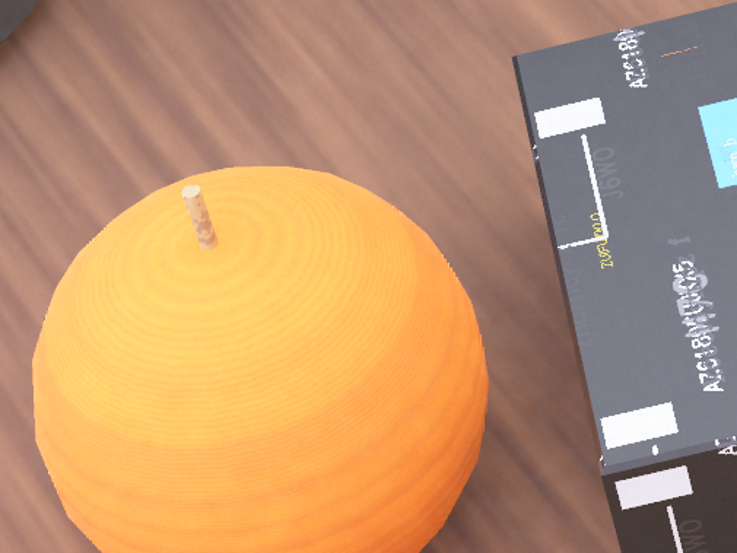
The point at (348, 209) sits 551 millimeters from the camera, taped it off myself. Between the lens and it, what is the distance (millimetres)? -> 551 millimeters.
